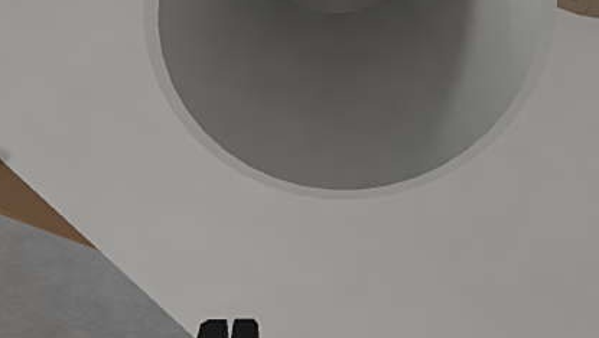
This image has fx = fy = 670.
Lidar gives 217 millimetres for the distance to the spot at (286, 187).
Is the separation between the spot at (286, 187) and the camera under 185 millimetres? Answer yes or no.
no

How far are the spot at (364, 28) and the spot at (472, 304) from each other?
I get 206 millimetres.

